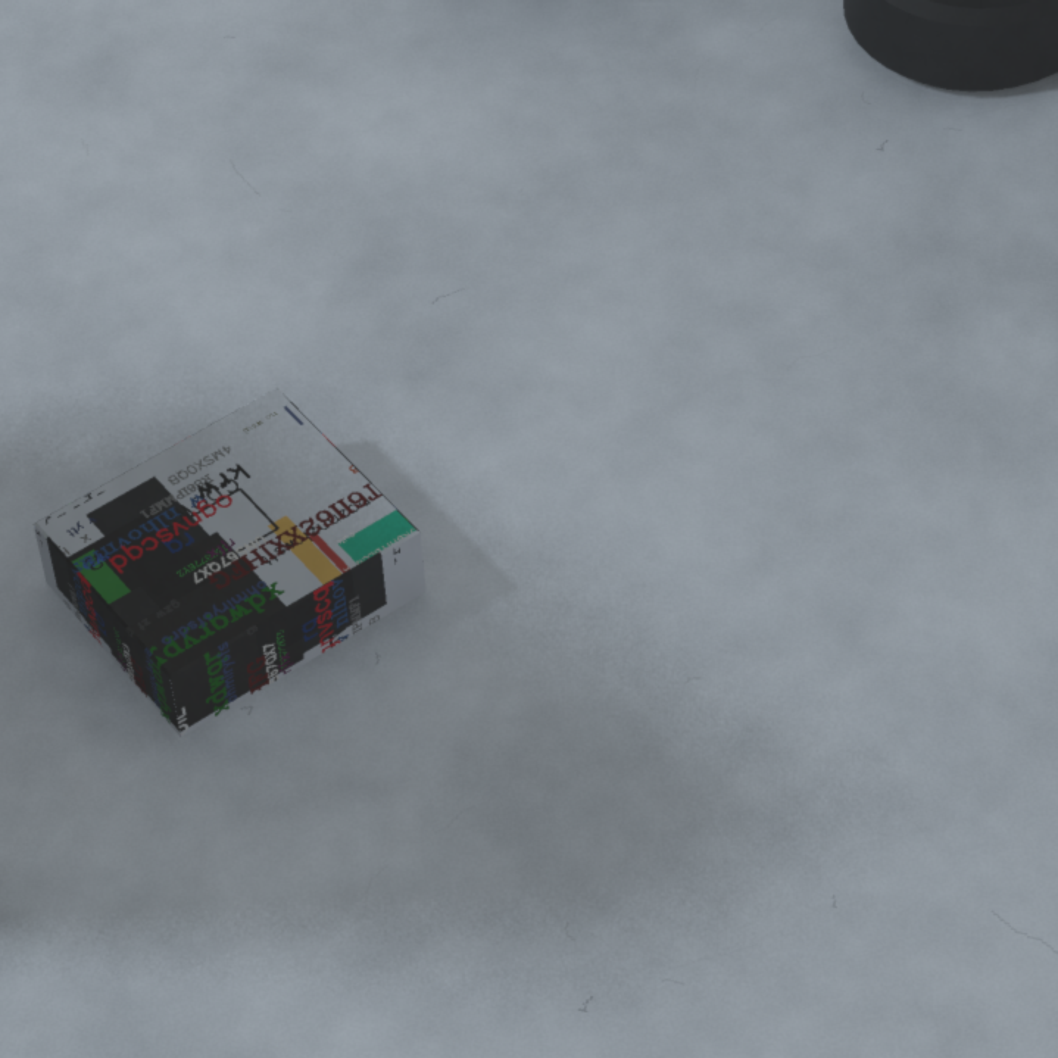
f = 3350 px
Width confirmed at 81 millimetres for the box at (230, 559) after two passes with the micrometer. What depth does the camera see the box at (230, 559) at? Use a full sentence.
The depth of the box at (230, 559) is 851 millimetres.
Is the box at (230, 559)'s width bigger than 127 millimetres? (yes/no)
No
